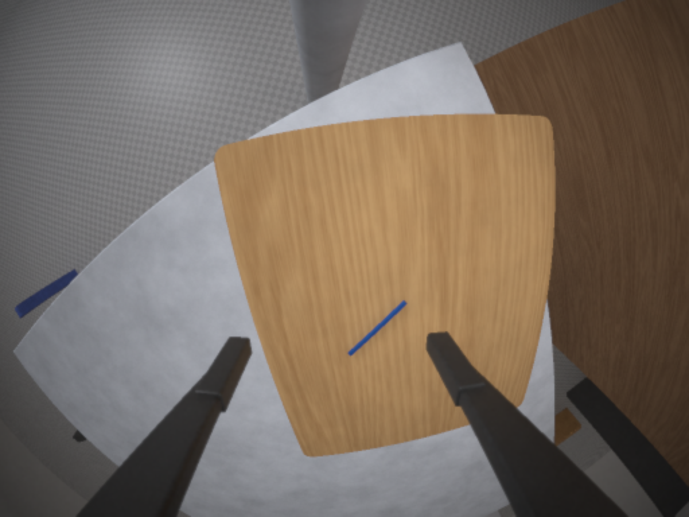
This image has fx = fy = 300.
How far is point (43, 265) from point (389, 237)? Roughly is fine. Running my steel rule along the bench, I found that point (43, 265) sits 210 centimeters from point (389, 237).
210 centimeters.
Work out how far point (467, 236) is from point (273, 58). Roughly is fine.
Around 117 centimeters.
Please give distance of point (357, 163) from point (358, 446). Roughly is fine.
Around 42 centimeters.
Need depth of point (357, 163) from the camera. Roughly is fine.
Around 29 centimeters.
